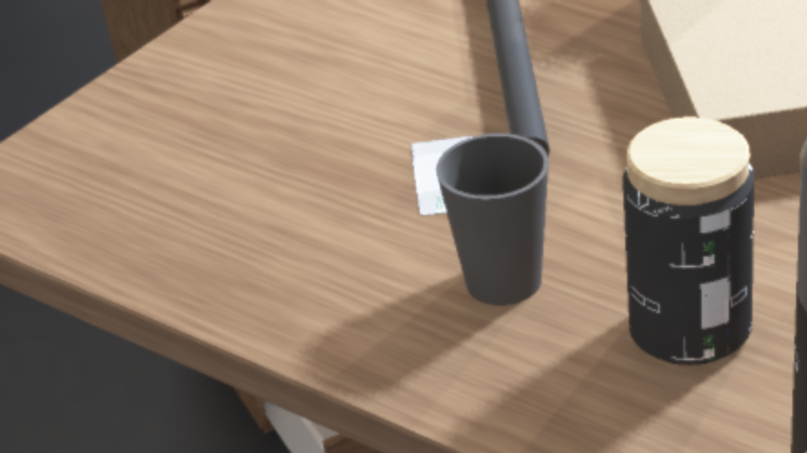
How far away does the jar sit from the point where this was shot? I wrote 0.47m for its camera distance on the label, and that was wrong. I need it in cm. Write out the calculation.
True size ≈ 7.4 cm
Edge pixels: (626, 241), (753, 241)
Apparent size = 753 - 626 = 127 px
Focal length ≈ 1870 px
Distance = focal length × true size / apparent size = 1870 × 7.4 / 127 = 109.0 cm
